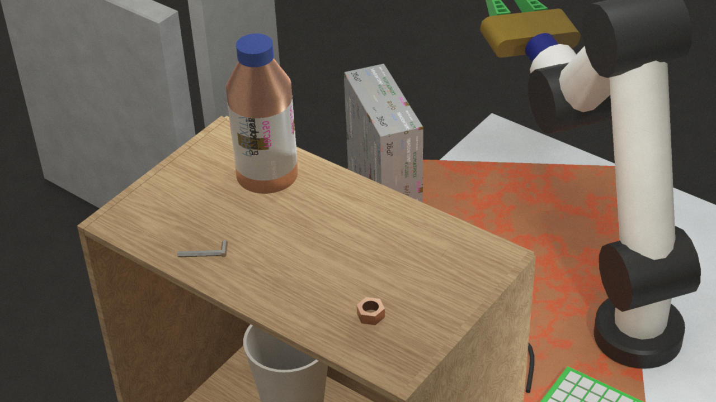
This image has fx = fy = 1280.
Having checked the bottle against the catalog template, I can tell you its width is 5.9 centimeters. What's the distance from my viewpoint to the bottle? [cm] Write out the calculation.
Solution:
Actual span ≈ 5.9 cm (as stated)
Opposite edges: (229, 116), (293, 110)
Span in the image = √((293 - 229)² + (116 - 110)²) = 64 px
Distance from the camera = focal length × actual span / span in the image = 1280 × 5.9 / 64 = 118.0 cm
